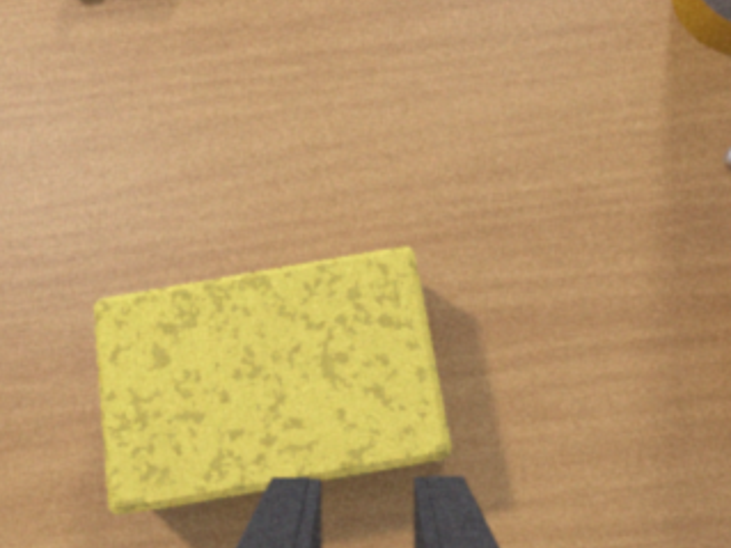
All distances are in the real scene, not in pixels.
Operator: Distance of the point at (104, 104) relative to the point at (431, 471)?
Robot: approximately 0.174 m
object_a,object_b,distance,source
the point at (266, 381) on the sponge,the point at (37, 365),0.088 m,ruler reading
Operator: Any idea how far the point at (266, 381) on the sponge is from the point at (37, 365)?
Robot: 0.088 m
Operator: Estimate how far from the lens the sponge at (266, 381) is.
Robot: approximately 0.185 m
